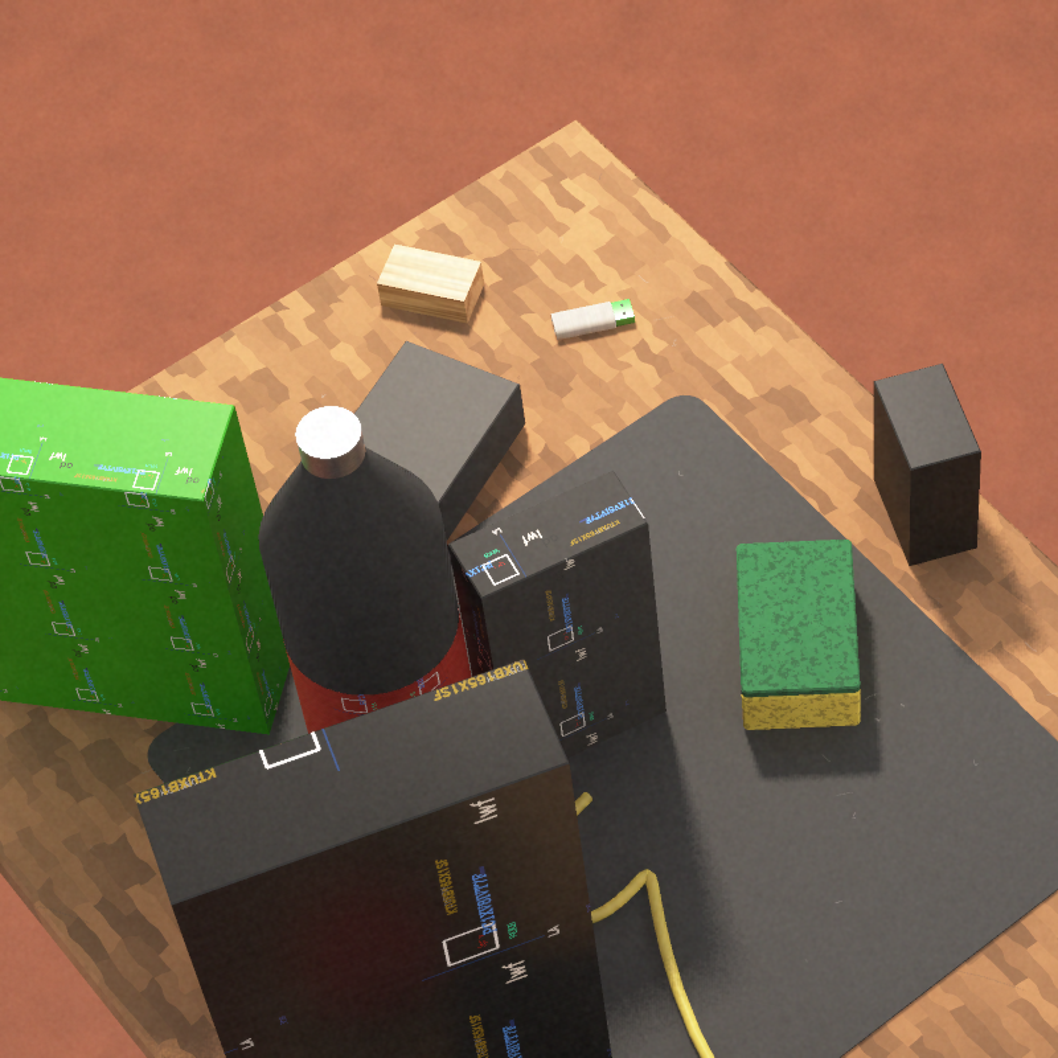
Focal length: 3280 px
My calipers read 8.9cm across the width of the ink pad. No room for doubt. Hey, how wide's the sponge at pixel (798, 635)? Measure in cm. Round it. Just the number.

6

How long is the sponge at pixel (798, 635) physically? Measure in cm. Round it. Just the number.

10

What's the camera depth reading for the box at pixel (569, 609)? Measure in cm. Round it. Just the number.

167

